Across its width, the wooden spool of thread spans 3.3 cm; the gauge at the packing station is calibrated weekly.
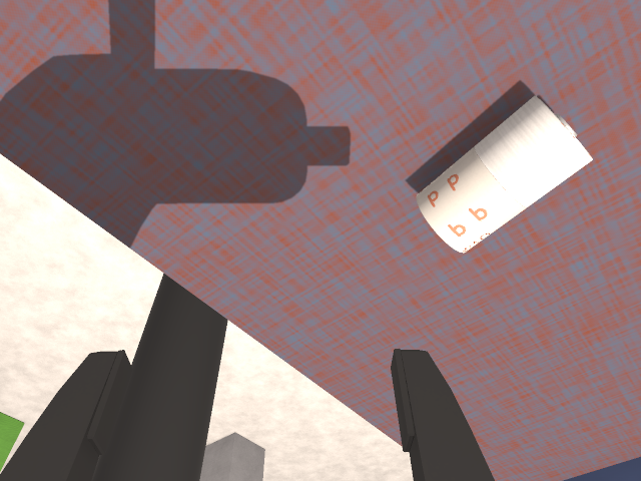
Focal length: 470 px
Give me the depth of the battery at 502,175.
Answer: Roughly 18 cm from the viewpoint.
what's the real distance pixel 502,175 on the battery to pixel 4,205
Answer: Straight line: 128 cm.
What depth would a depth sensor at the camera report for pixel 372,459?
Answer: About 197.3 cm.
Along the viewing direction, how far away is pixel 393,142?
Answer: Its depth is about 20.3 cm.
